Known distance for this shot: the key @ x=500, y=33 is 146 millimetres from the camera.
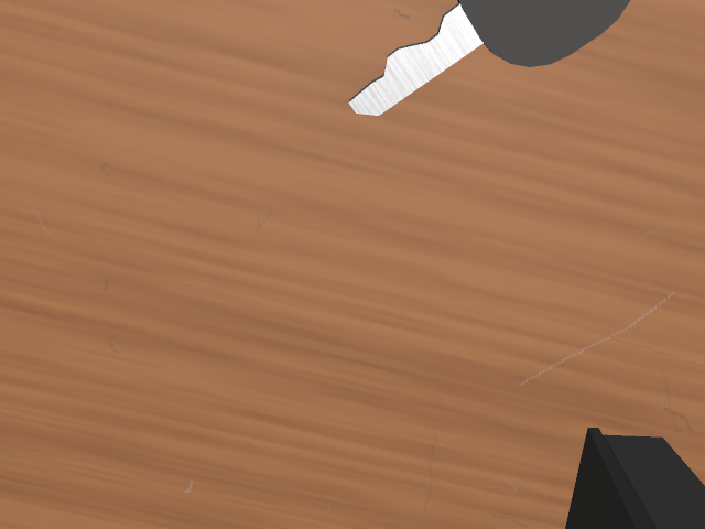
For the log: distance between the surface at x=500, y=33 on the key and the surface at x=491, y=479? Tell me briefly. 137 millimetres
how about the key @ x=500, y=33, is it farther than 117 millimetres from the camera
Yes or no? Yes.
